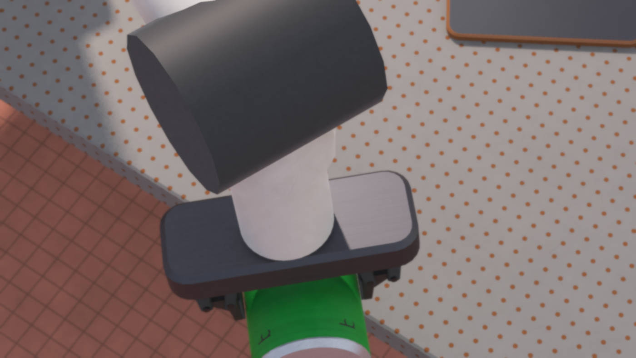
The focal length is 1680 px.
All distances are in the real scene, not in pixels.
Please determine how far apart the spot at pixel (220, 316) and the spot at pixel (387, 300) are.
About 76.7 cm.

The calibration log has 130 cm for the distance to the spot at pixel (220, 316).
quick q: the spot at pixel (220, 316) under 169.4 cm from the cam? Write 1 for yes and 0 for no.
1

